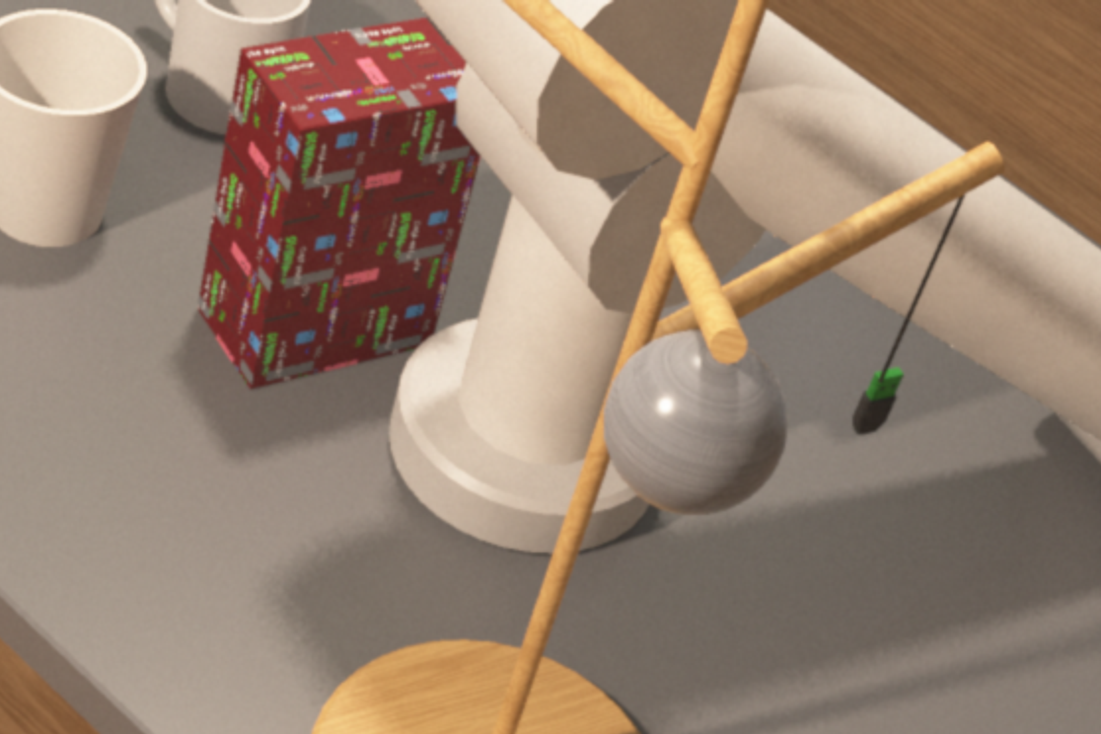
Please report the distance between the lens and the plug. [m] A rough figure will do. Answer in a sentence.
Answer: Along the camera's viewing axis, the plug is 0.98m out.
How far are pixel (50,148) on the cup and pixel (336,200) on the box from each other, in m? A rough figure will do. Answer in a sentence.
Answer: As the crow flies, pixel (50,148) on the cup to pixel (336,200) on the box is 0.15m.
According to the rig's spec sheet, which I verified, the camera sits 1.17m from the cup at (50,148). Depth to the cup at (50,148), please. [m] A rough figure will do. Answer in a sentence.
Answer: Seen from the camera, the cup at (50,148) lies at a depth of 1.17m.
